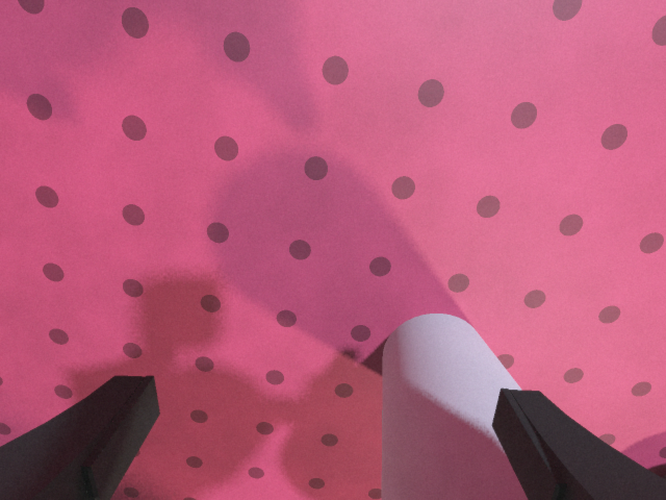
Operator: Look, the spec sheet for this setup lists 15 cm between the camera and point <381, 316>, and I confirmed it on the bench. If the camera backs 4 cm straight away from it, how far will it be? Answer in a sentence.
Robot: That would be 19 cm.
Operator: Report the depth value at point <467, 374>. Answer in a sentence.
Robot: That's 11.1 cm.
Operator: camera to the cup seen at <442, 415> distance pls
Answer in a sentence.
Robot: The camera is 9.8 cm from the cup seen at <442, 415>.
